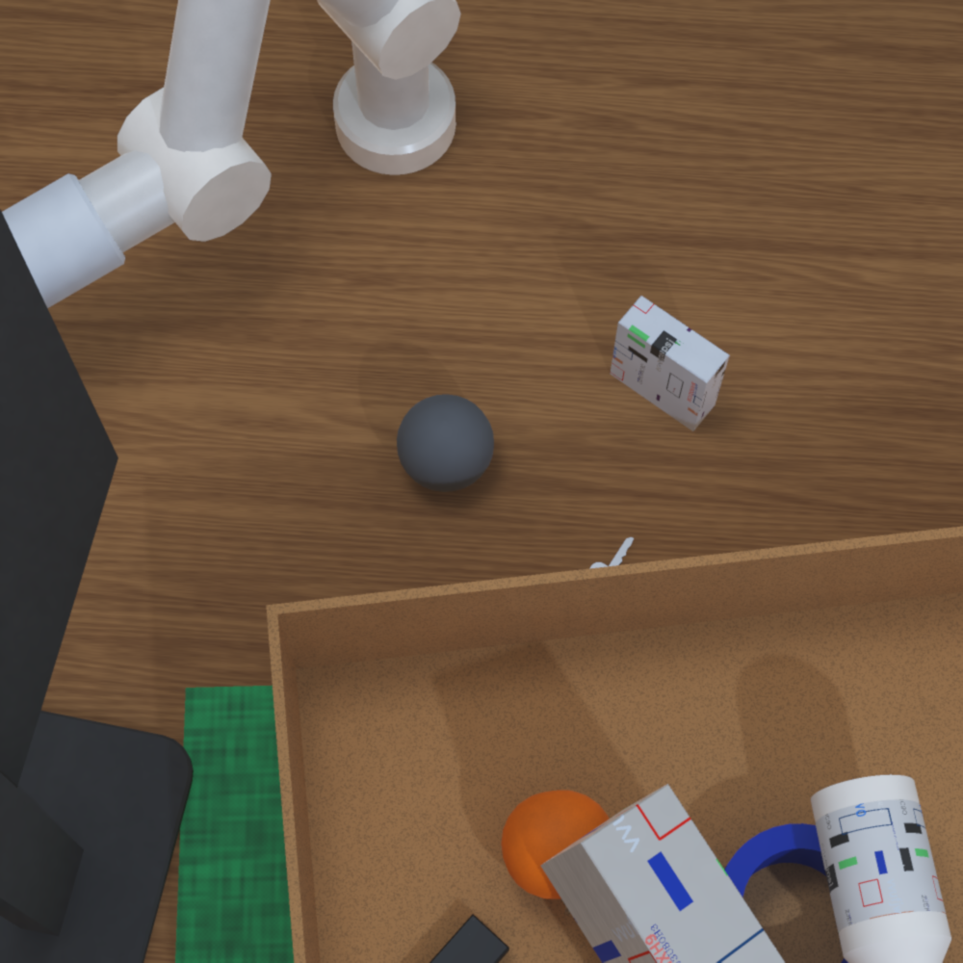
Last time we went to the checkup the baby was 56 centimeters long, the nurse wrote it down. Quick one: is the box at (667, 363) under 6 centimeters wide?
nope
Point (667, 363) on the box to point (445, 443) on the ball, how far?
16 centimeters
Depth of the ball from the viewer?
118 centimeters
